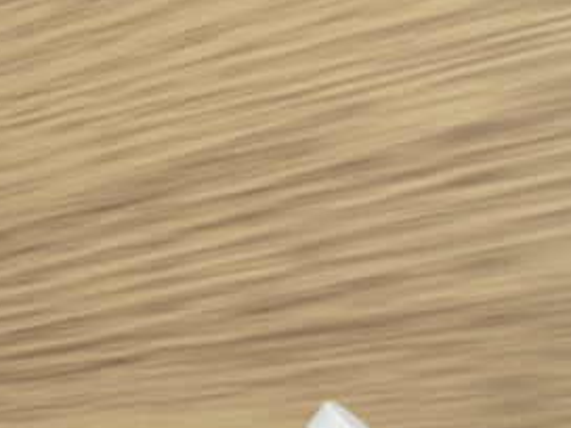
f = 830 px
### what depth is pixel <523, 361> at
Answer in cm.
14.2 cm

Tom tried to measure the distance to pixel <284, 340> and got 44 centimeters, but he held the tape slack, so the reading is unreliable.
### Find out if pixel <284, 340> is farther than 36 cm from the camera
no

